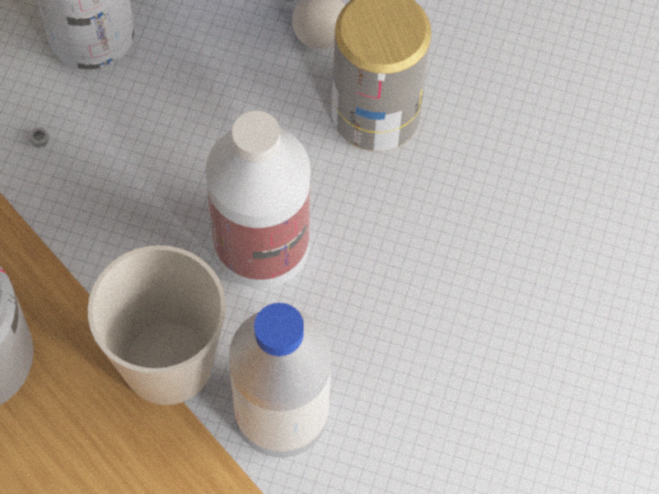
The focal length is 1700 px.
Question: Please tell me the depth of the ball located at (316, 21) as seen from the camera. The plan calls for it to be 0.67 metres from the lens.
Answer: 1.256 metres

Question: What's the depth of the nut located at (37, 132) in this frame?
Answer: 1.254 metres

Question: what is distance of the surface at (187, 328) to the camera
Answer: 1.19 metres

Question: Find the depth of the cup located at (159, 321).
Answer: 1.188 metres

